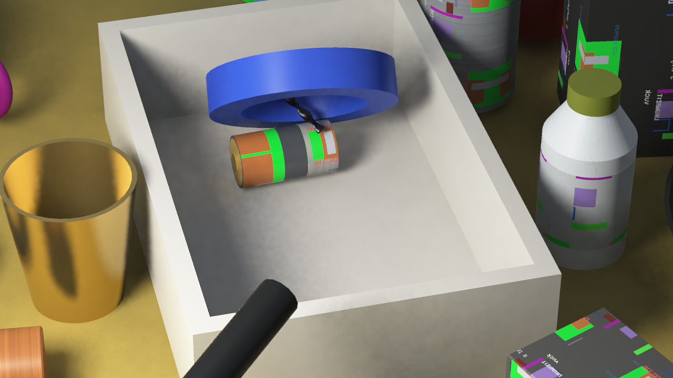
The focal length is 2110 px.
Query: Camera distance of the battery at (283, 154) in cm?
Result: 128 cm
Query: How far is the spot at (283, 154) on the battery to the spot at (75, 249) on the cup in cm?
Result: 17.5 cm
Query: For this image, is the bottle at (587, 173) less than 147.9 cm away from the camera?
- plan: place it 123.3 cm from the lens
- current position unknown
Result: yes
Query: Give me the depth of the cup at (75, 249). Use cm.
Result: 115.7 cm
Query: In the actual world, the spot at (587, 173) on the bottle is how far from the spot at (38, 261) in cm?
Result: 31.3 cm
